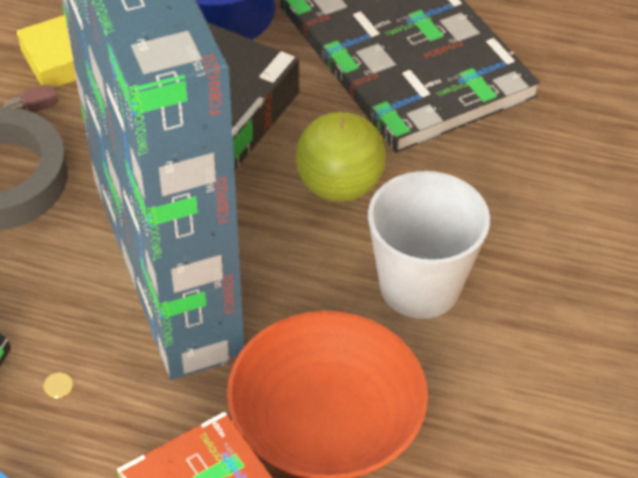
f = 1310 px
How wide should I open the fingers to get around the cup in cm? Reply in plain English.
The physical width of the cup comes out to 7.9 cm.

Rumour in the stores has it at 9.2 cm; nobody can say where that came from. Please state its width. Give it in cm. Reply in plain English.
For the cup, the width is 7.9 cm.

